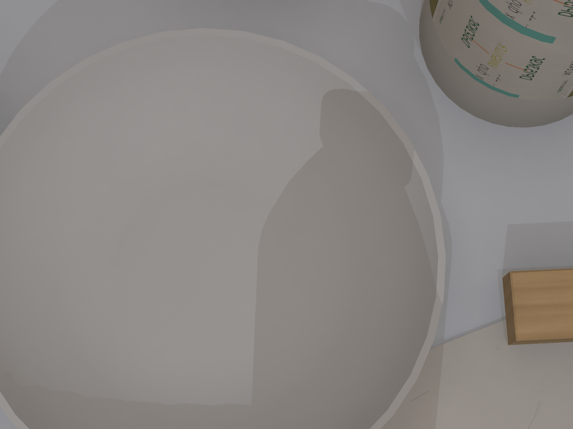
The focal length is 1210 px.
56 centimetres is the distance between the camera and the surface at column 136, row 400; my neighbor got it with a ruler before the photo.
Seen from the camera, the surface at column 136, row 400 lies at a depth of 56 centimetres.
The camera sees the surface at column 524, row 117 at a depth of 58 centimetres.
